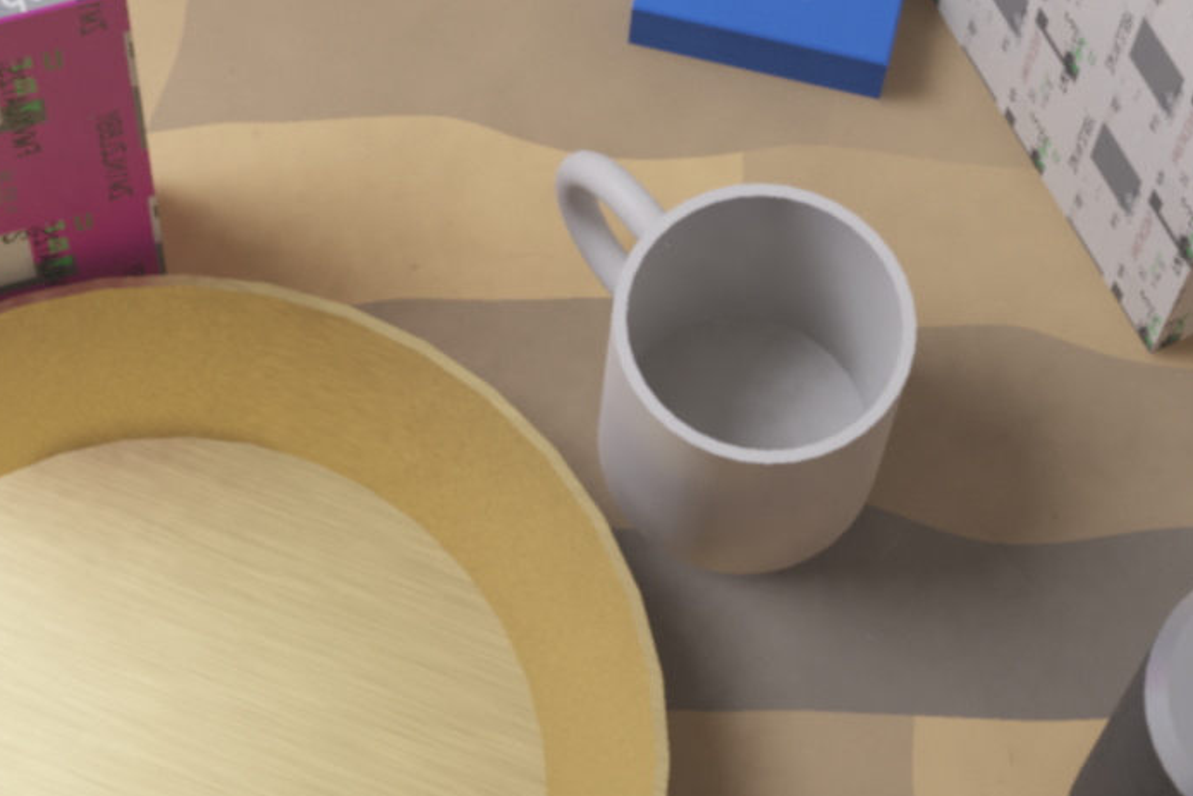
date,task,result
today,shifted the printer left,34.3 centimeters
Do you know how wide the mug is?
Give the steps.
Depth ≈ 88.5 cm
Edges: (606, 372), (915, 321)
Size in the image = sqrt((915 - 606)^2 + (372 - 321)^2) = 313 px
Focal length ≈ 3740 px
Actual size = depth * size in the image / focal length = 88.5 * 313 / 3740 = 7.4 cm
